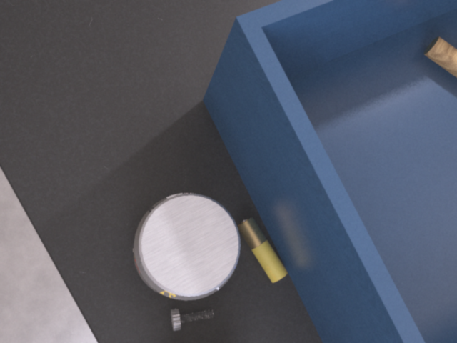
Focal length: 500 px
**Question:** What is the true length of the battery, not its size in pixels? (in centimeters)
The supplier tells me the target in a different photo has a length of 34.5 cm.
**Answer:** 6.6 cm

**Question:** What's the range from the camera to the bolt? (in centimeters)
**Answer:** 45.9 cm

